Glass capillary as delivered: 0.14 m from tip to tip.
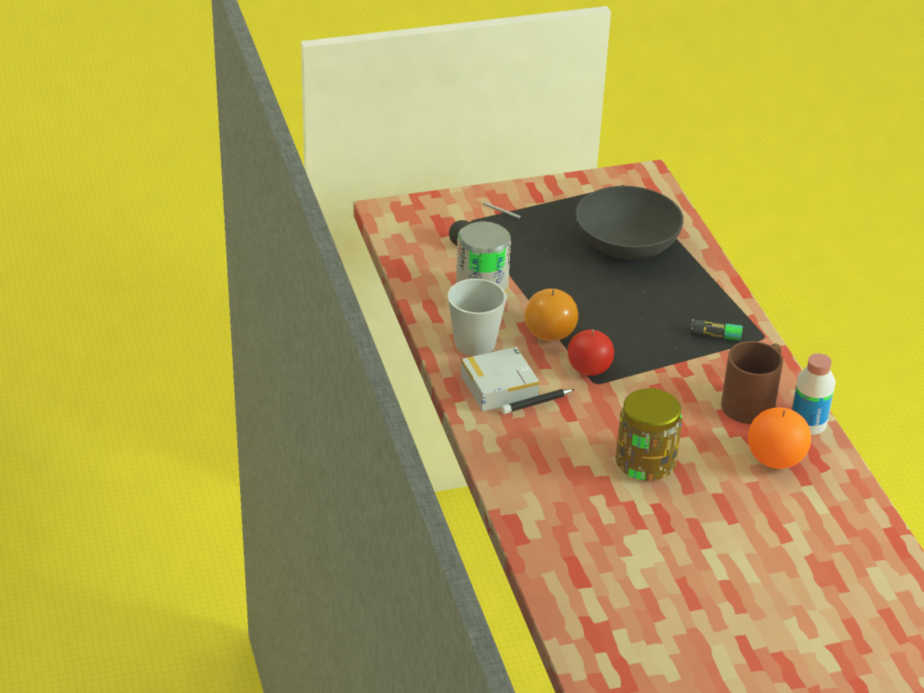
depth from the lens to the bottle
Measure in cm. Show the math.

Physical span: about 10.0 cm
Edge pixels: (807, 425), (821, 353)
Span in pixels = sqrt((821 - 807)^2 + (425 - 353)^2) = 73 px
Focal length: about 1890 px
Distance from the camera = focal length * physical span / span in pixels = 1890 * 10.0 / 73 = 258.9 cm
